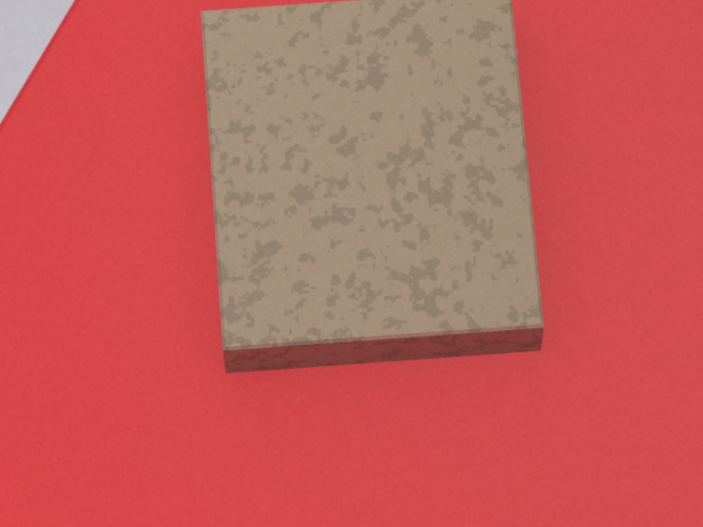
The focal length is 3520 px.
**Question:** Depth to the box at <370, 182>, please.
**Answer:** 94.6 centimeters

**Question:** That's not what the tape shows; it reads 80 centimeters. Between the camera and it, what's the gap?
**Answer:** 80 centimeters

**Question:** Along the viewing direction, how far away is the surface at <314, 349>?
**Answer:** 79.1 centimeters

